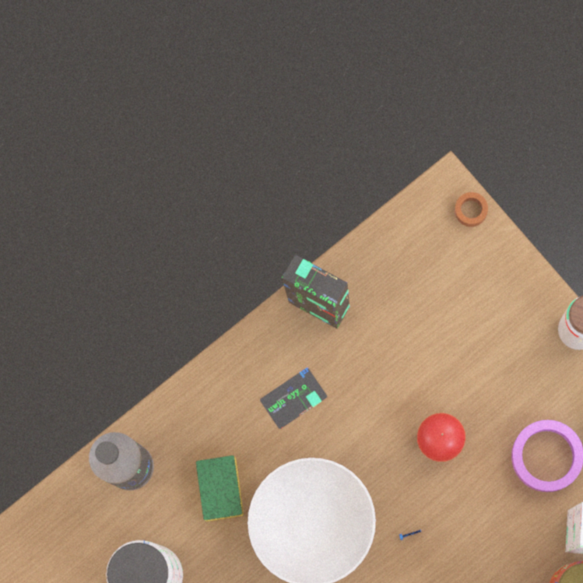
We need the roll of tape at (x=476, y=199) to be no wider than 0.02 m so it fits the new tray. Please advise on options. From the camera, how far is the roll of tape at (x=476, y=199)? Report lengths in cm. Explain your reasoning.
Physical span ≈ 4.9 cm
Opposite edges: (454, 209), (487, 209)
Span in pixels = 487 - 454 = 33 px
Focal length ≈ 1630 px
Distance from the camera = focal length * physical span / span in pixels = 1630 * 4.9 / 33 = 242.0 cm
